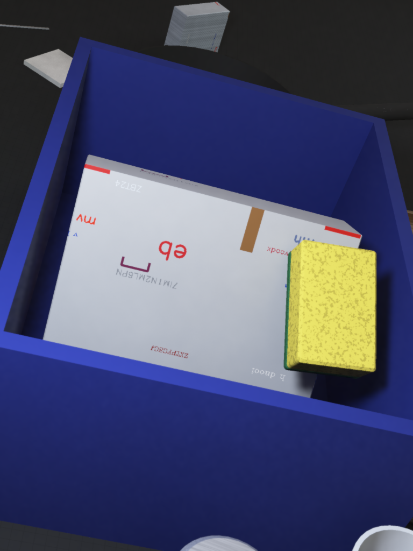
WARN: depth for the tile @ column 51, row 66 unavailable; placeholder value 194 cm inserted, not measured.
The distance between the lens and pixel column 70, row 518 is 59 cm.
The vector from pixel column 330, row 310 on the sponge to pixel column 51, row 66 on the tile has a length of 61 cm.
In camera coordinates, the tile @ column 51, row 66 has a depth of 107 cm.
